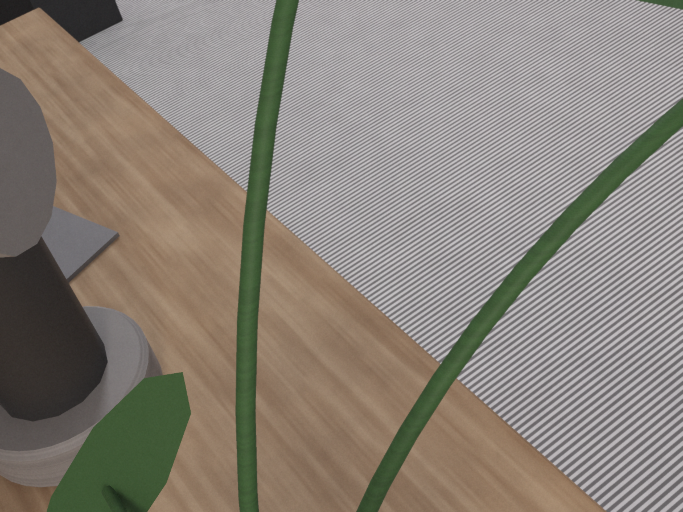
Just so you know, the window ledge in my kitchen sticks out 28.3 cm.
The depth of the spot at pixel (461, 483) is 47.3 cm.
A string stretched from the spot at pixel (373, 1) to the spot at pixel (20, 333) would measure 217.7 cm.
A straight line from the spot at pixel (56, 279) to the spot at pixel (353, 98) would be 174.6 cm long.
